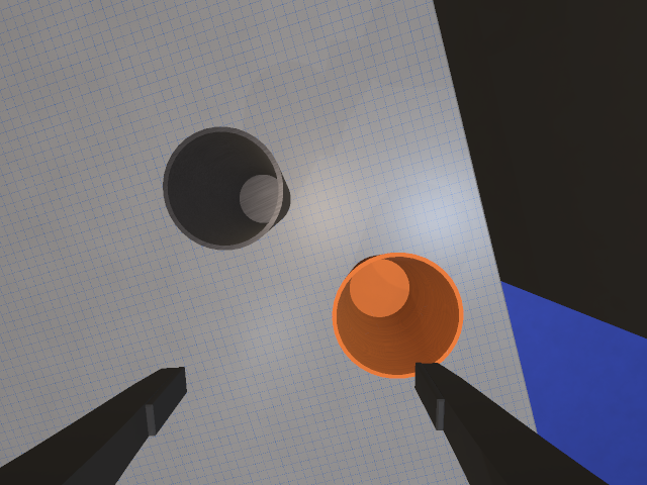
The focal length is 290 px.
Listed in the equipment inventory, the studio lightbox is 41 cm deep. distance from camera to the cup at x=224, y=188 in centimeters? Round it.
25
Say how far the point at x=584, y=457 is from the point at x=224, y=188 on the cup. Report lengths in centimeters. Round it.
155
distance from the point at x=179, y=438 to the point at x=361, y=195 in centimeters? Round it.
32
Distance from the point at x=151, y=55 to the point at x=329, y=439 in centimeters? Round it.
42
